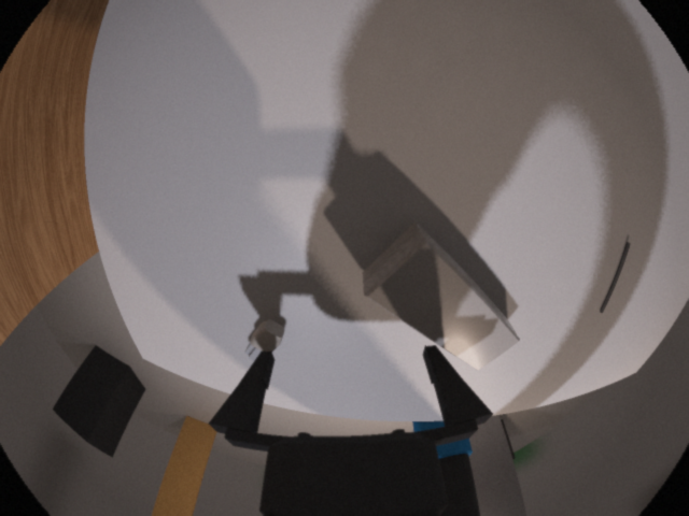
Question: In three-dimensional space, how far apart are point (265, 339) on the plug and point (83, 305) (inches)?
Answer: 94.9 inches

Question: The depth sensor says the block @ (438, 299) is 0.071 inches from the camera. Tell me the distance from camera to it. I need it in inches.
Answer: That 0.071 inches doesn't fit this picture. I'd estimate 3.9 inches.

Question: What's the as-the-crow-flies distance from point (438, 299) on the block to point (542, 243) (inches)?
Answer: 2.9 inches

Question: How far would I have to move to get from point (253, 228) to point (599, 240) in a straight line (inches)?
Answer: 8.5 inches

